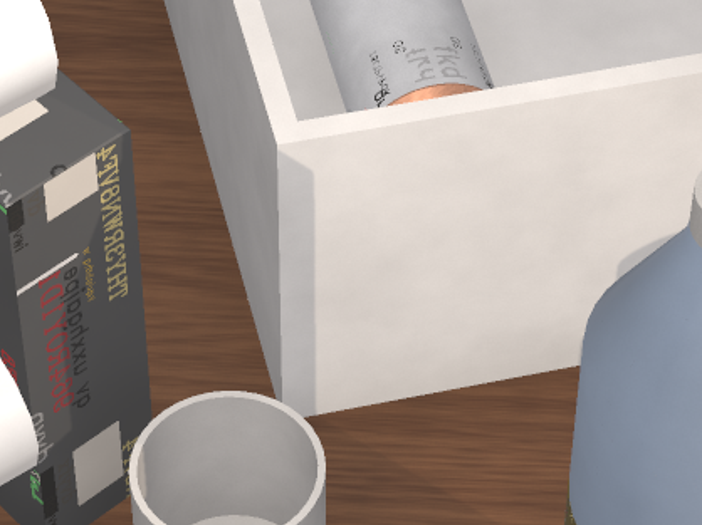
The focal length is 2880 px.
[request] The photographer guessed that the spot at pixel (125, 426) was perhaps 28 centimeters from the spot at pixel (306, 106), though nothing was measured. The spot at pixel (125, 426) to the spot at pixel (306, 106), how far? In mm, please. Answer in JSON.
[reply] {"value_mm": 234}
